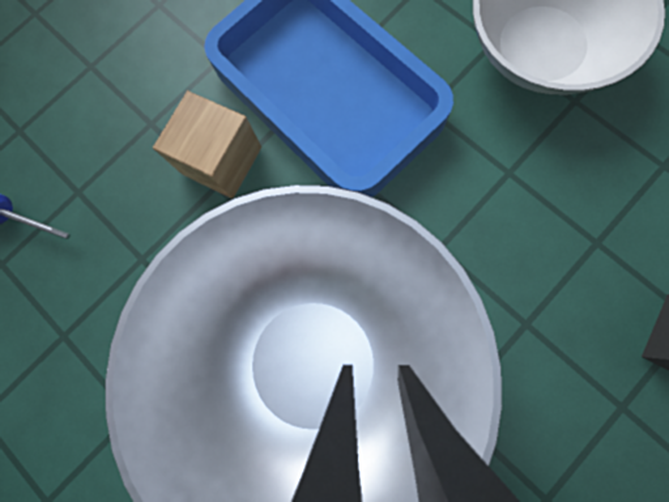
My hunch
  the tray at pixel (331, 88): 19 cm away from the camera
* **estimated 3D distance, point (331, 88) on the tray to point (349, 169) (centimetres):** 5.2
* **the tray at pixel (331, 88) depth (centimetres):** 24.3
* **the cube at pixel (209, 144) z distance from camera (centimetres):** 20.5
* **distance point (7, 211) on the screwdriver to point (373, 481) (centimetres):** 24.4
